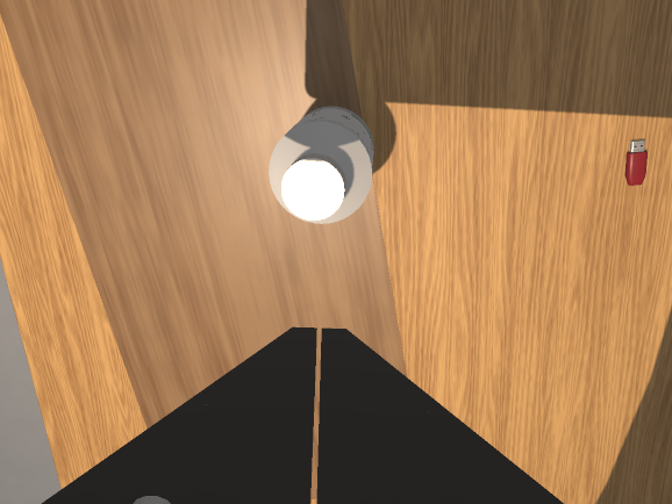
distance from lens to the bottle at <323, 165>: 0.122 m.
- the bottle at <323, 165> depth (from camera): 0.122 m
